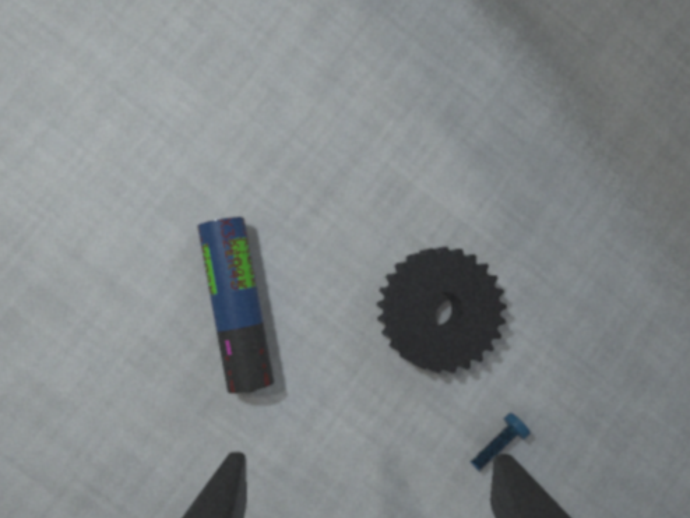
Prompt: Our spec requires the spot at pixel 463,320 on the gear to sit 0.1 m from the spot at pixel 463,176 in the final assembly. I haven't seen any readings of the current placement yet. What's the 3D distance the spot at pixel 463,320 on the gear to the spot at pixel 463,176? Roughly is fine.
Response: 0.06 m

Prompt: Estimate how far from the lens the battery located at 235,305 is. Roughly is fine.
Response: 0.23 m

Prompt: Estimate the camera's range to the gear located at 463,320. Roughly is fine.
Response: 0.24 m

